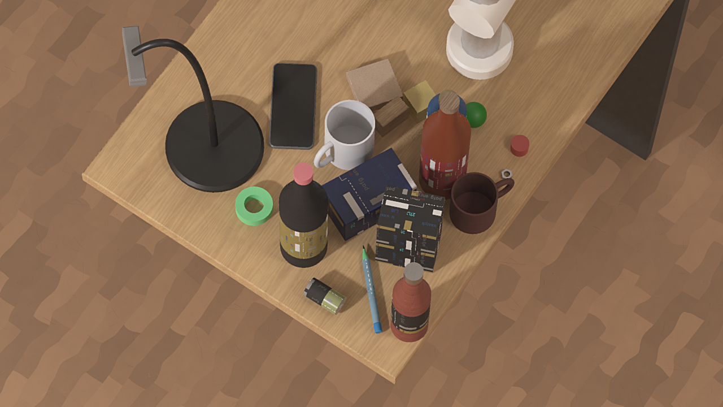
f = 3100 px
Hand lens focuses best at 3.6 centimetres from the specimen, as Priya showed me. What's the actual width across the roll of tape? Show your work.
Distance from the camera ≈ 495.9 cm
Endpoints: (235, 206), (272, 206)
Span in the image = 272 − 235 = 37 px
Physical span = distance from the camera × span in the image ÷ focal length = 495.9 × 37 ÷ 3100 = 5.9 cm
